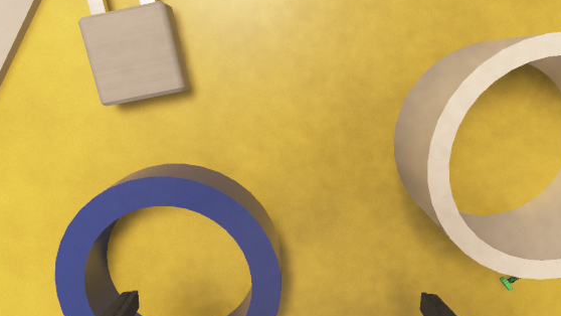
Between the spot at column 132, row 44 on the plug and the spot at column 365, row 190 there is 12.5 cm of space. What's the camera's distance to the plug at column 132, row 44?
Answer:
The camera is 17.2 cm from the plug at column 132, row 44.
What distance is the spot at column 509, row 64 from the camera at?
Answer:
That's 14 cm.
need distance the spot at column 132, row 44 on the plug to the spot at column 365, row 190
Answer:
You said it's 12.5 cm.
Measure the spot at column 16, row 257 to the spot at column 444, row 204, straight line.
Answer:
It comes to 20.7 cm.
